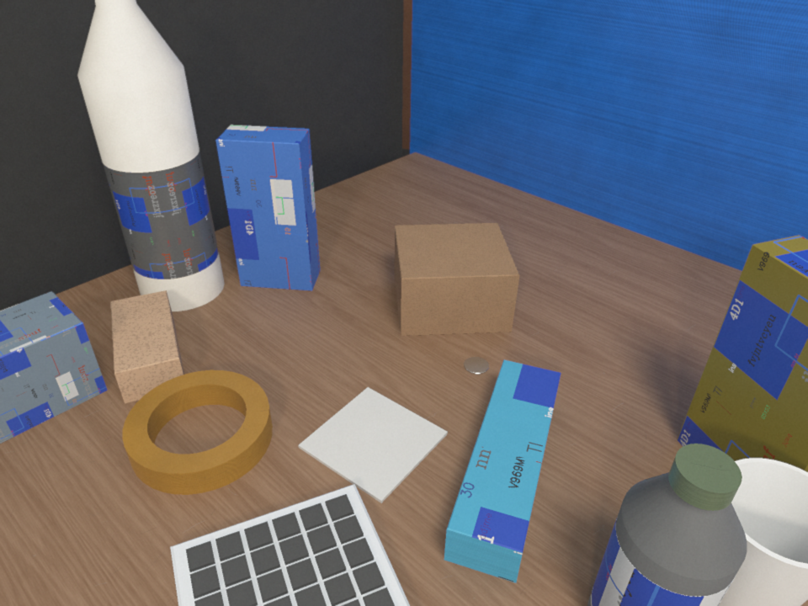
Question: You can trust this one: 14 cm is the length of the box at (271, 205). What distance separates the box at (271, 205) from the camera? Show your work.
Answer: Physical span ≈ 14.0 cm (given)
Edges: (262, 126), (274, 288)
Span in the image = √((274 - 262)² + (288 - 126)²) = 162 px
Focal length ≈ 620 px
Distance = focal length × physical span / span in the image = 620 × 14.0 / 162 = 53.6 cm
